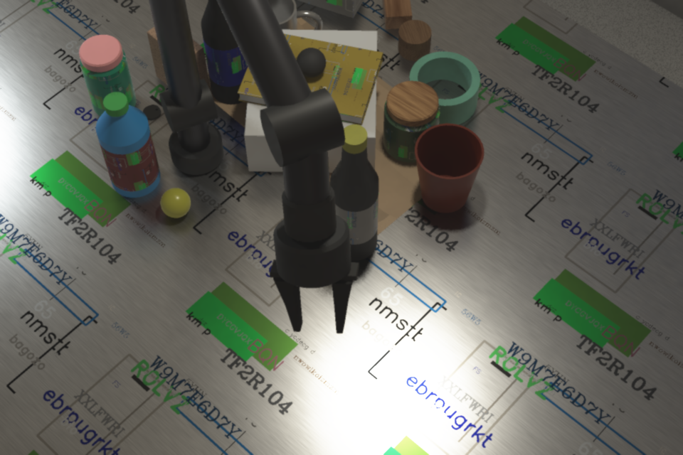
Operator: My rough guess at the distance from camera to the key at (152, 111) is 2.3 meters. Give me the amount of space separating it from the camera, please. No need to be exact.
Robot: 1.7 meters
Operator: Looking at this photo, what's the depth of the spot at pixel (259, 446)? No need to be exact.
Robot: 1.4 meters
